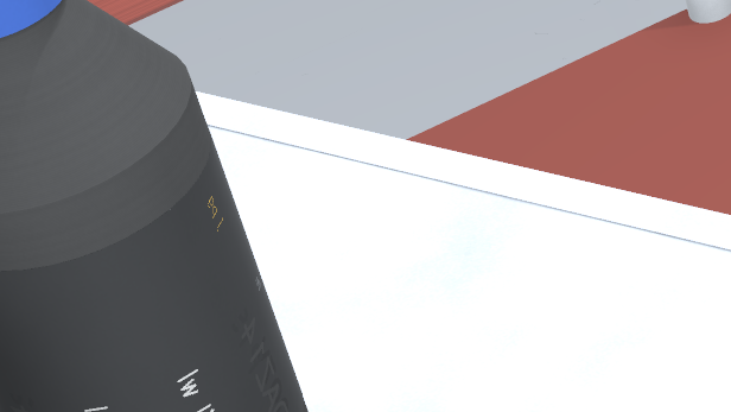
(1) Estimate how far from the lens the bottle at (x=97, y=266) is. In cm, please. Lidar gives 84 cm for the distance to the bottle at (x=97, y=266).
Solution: 84 cm
